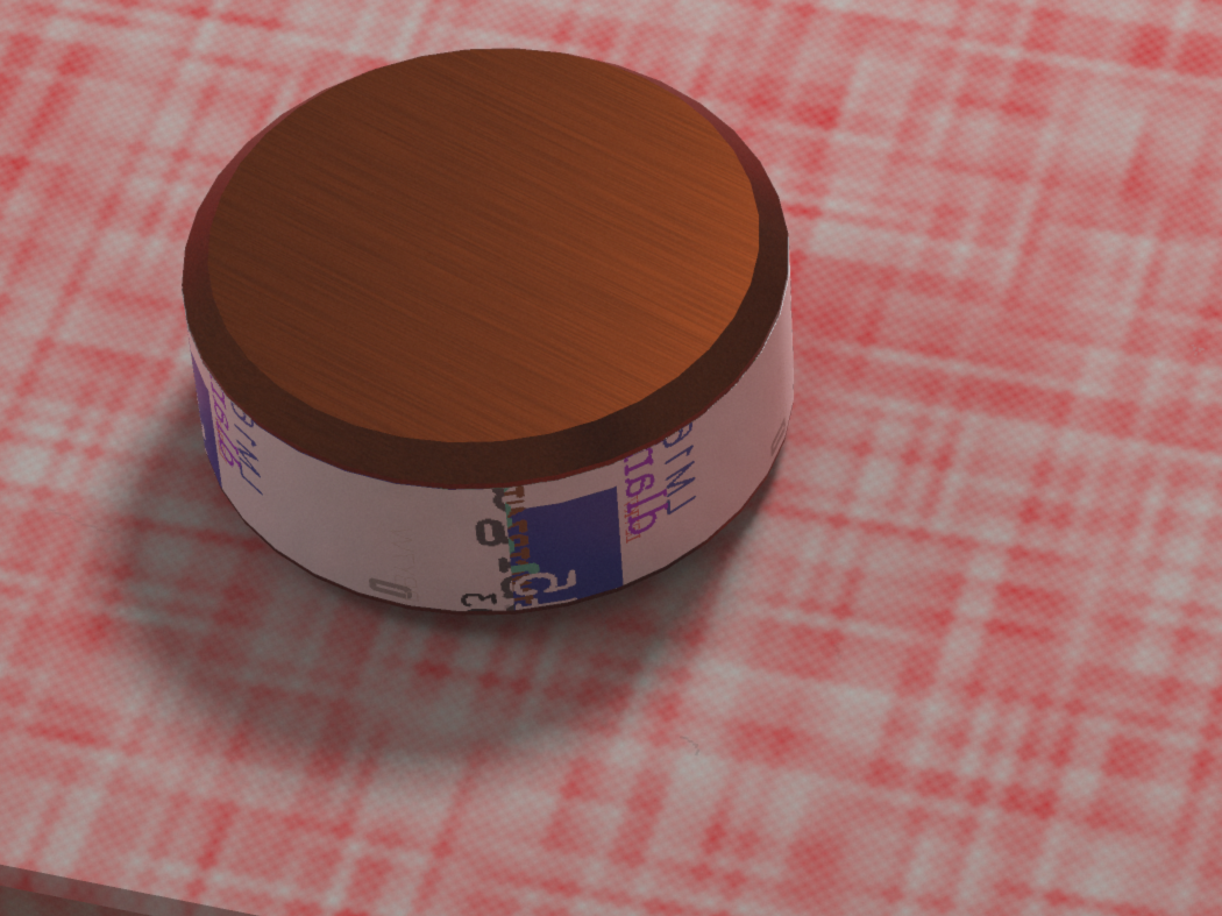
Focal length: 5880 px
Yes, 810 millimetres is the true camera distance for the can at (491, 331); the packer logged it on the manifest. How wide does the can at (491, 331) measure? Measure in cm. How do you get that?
Distance from the camera = 81.0 cm (from the question)
Edges: (193, 374), (790, 289)
Apparent span = sqrt((790 - 193)**2 + (374 - 289)**2) = 603 px
Actual span = distance from the camera * apparent span / focal length = 81.0 * 603 / 5880 = 8.3 cm
